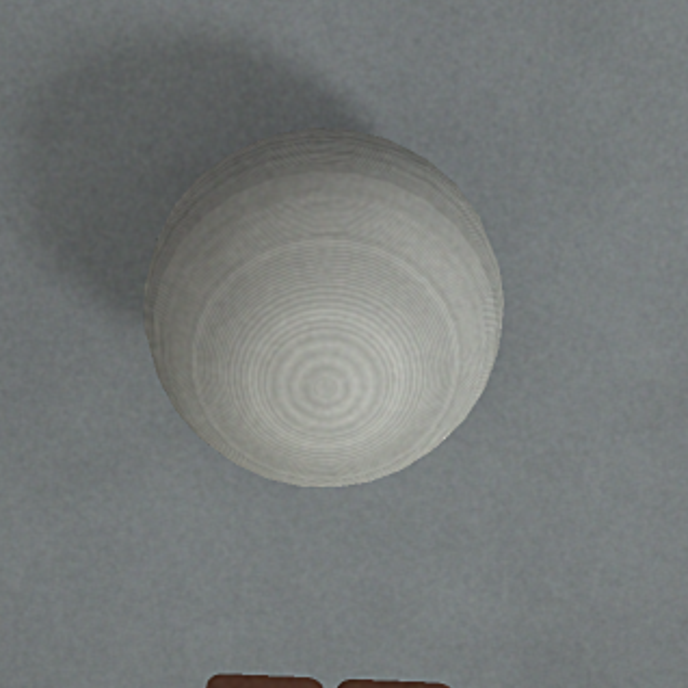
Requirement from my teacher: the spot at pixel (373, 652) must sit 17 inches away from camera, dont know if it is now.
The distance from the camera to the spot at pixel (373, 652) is 10.3 inches.
